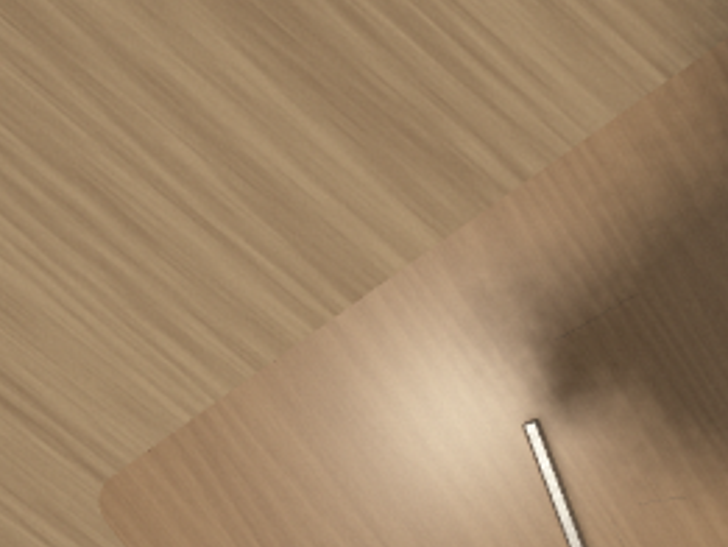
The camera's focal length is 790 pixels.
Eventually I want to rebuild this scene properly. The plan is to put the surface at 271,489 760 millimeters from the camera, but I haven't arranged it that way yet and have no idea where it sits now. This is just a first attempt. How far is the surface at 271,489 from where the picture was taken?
237 millimeters
